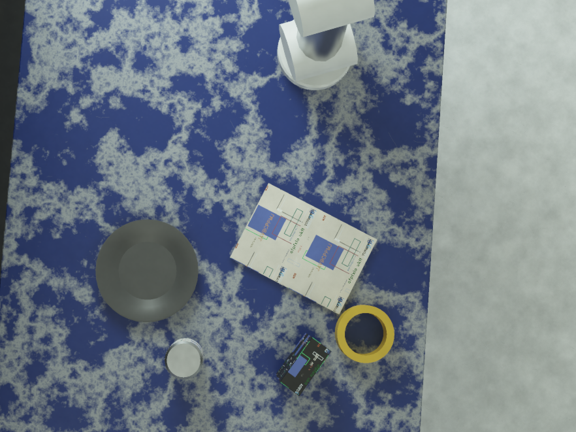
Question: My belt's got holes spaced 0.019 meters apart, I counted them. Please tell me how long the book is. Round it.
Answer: close to 0.2 meters

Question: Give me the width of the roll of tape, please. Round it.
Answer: I'd put it at 0.1 meters.

